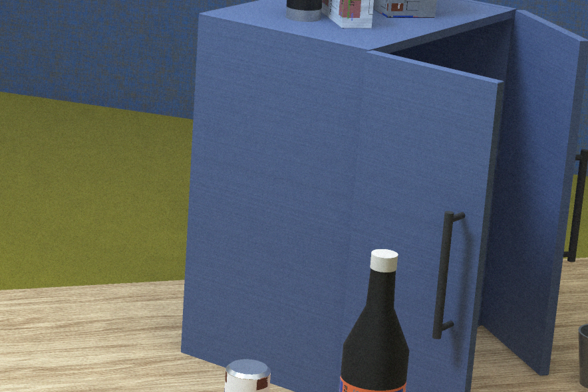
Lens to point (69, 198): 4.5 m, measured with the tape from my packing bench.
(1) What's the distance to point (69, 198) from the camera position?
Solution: 4.5 m.
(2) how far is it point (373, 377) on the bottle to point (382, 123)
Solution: Roughly 0.31 m.
